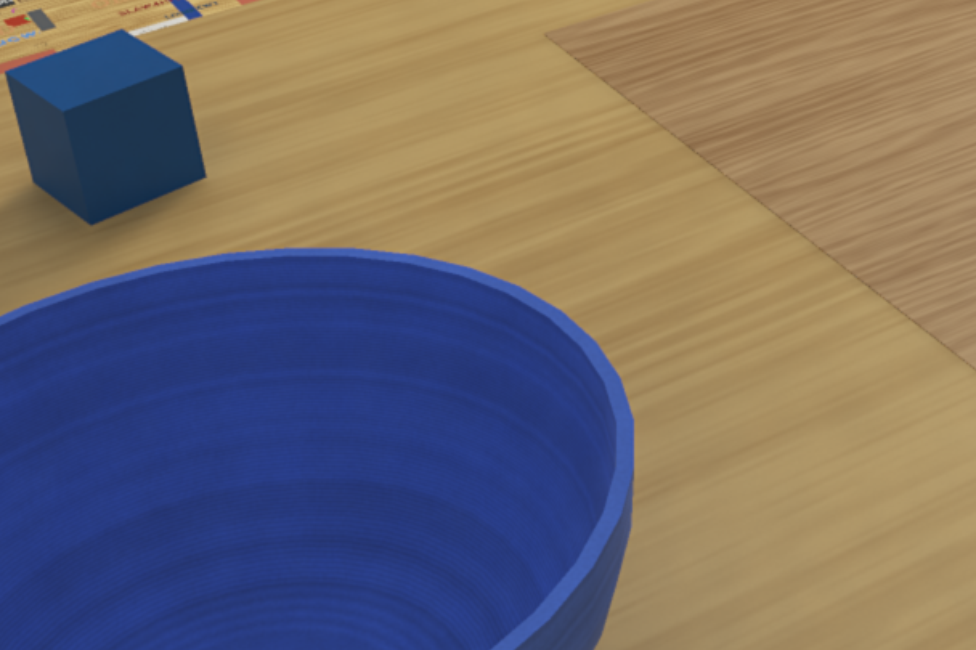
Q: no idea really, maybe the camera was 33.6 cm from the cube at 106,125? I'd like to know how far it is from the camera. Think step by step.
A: Physical span ≈ 4.7 cm
Opposite edges: (25, 156), (188, 97)
Span in the image = √((188 - 25)² + (156 - 97)²) = 173 px
Focal length ≈ 2130 px
Distance from the camera = focal length · physical span / span in the image = 2130 · 4.7 / 173 = 57.9 cm
